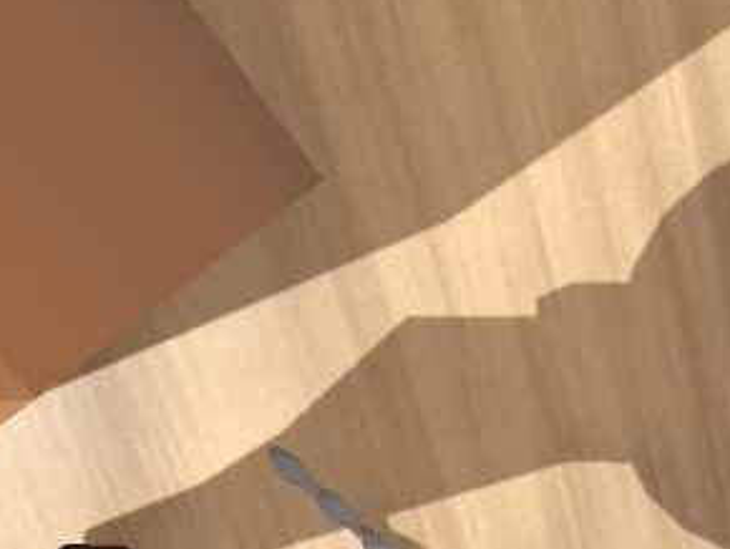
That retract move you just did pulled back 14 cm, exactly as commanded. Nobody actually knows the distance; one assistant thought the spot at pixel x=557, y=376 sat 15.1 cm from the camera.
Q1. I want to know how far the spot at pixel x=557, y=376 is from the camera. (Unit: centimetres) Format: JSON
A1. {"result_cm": 10.3}

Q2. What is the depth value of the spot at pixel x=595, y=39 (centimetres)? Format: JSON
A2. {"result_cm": 9.2}

